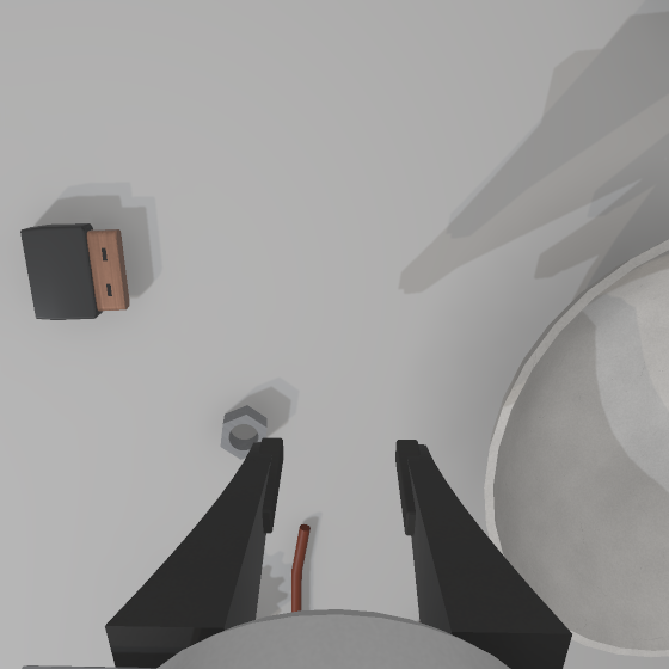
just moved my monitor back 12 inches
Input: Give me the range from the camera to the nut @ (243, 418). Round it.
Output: The camera is 8 inches from the nut @ (243, 418).
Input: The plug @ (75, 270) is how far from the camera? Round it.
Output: Maybe 7 inches.
